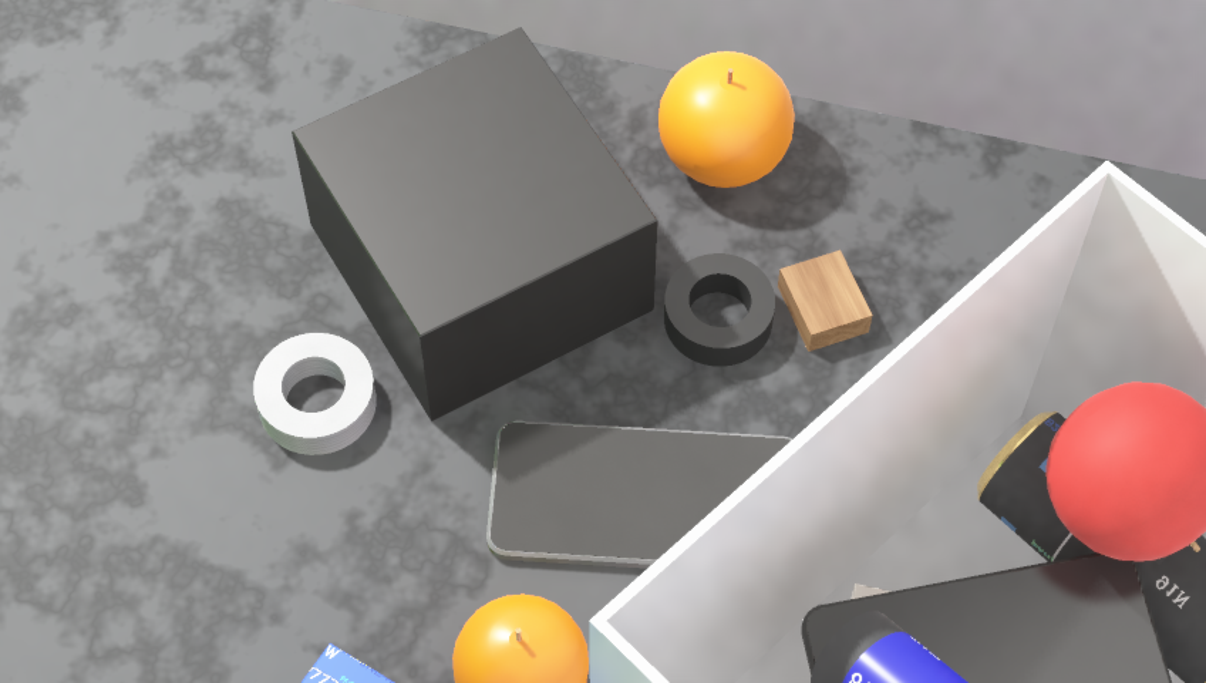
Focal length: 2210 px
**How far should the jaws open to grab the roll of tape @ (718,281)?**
5.6 cm

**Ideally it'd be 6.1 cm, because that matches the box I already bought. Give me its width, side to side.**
5.6 cm

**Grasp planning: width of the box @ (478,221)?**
15.1 cm

